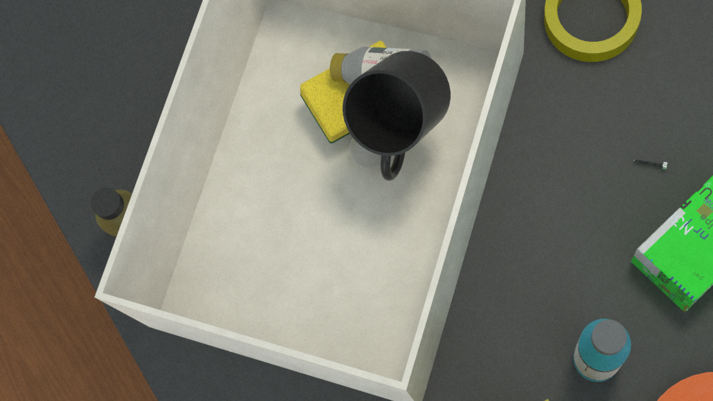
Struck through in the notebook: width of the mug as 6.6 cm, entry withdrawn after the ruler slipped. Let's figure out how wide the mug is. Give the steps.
Depth ~ 107.1 cm
Opposite edges: (356, 78), (427, 134)
Span in the image = sqrt((427 - 356)**2 + (134 - 78)**2) = 90 px
Focal length ~ 1140 px
Physical span = depth * span in the image / focal length = 107.1 * 90 / 1140 = 8.5 cm
